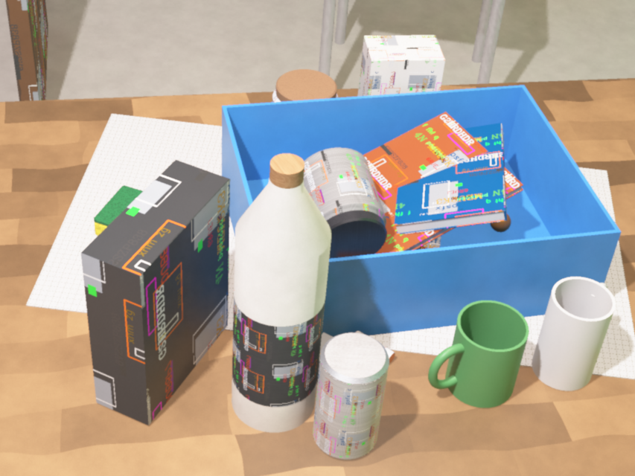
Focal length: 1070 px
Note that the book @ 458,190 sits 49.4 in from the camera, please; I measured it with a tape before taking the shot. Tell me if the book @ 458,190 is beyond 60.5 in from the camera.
no
